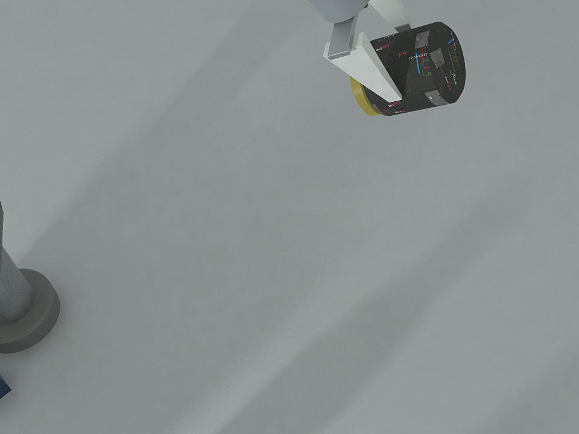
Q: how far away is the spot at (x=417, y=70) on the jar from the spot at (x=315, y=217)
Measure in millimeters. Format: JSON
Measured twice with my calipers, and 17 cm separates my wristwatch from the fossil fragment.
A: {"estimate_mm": 356}
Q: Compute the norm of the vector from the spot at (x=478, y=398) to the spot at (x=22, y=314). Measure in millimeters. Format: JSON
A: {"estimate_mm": 585}
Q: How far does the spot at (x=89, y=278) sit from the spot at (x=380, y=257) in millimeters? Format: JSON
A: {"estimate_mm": 411}
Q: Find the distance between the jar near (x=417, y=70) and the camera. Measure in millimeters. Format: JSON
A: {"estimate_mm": 678}
